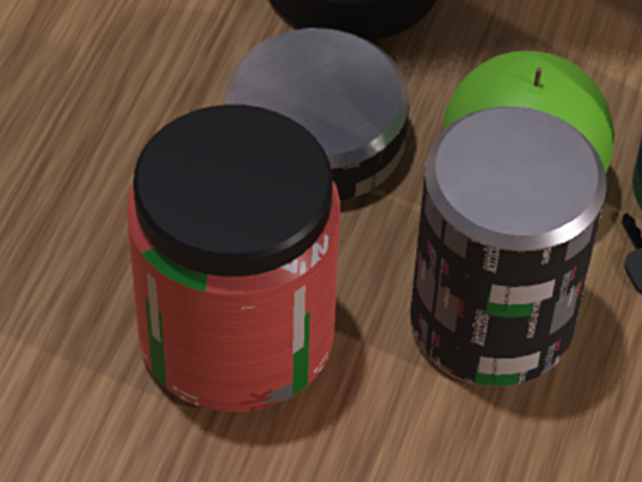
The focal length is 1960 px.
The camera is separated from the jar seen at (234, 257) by 0.758 metres.
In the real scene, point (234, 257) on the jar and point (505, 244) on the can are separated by 0.106 metres, point to point.
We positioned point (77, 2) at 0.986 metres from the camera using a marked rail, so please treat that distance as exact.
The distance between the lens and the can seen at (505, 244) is 0.771 metres.
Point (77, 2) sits 0.986 metres from the camera.
